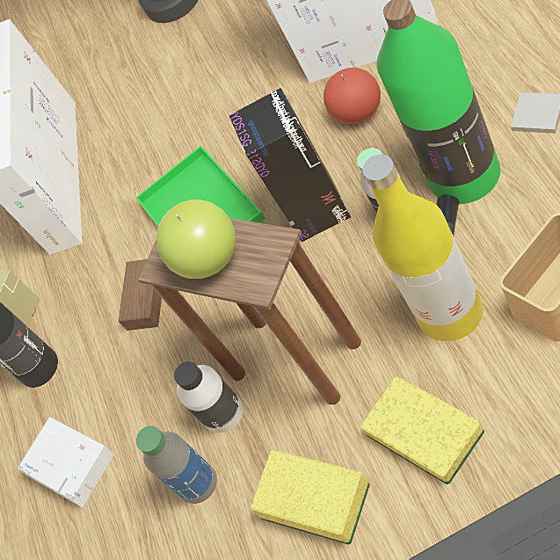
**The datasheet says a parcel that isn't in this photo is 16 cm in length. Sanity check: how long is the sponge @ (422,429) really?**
11 cm

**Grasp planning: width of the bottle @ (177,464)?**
5 cm

